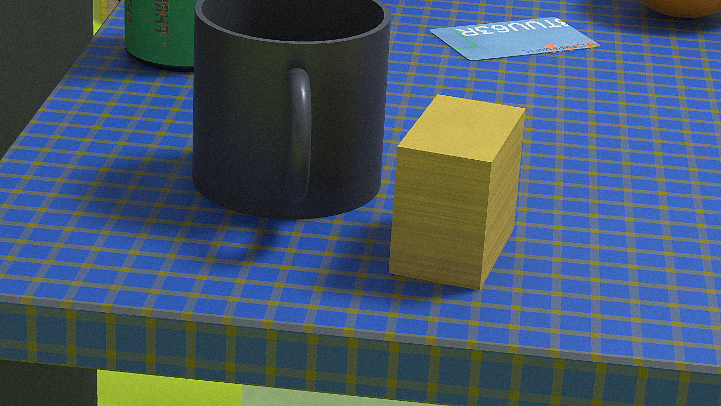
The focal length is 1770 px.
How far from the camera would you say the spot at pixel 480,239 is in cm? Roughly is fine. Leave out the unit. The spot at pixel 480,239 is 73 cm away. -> 73
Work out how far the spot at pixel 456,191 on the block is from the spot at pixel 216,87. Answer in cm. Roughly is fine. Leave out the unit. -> 13
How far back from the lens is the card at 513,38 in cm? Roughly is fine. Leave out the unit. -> 103
